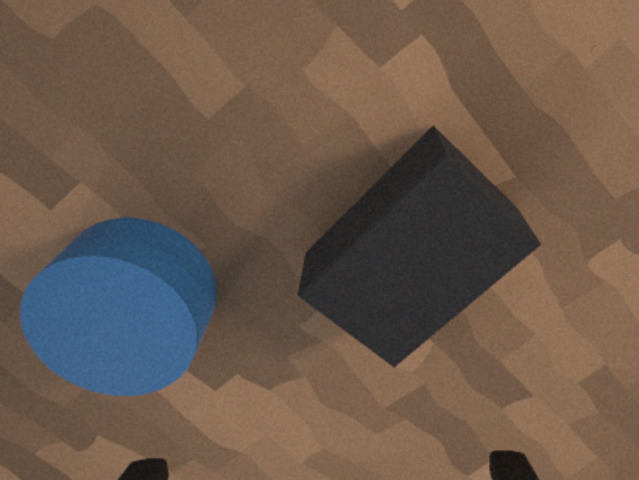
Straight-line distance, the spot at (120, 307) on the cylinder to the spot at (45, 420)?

0.106 metres

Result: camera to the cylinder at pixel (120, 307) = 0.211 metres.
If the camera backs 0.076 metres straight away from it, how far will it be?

0.287 metres

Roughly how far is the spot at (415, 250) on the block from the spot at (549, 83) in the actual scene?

0.081 metres

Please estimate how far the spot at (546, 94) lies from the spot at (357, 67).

0.072 metres

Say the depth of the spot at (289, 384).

0.266 metres

